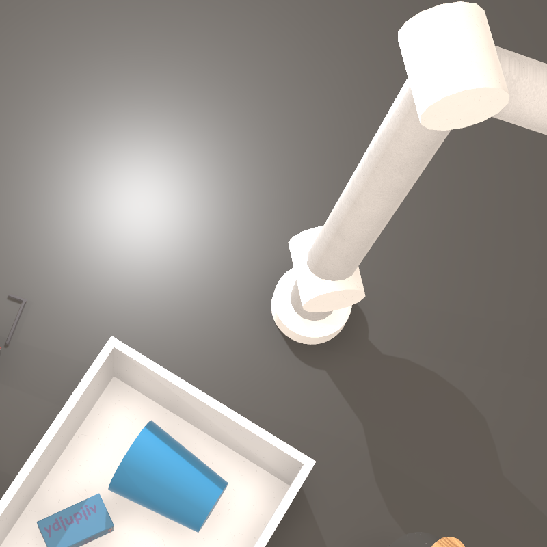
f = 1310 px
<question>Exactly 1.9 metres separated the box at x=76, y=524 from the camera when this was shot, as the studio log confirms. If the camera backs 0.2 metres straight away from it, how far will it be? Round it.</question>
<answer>That comes to 2.1 metres.</answer>
